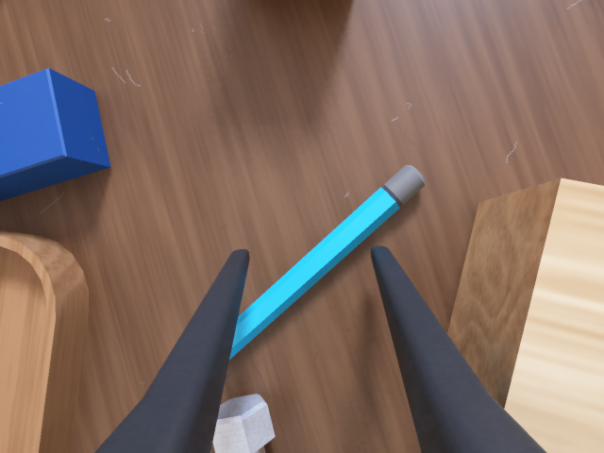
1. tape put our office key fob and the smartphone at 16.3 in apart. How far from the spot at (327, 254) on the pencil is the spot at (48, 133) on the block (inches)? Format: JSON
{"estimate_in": 3.2}
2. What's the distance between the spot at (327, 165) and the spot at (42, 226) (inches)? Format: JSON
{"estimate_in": 3.8}
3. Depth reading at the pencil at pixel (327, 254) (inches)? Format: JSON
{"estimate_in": 4}
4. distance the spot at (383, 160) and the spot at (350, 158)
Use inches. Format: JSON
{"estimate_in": 0.4}
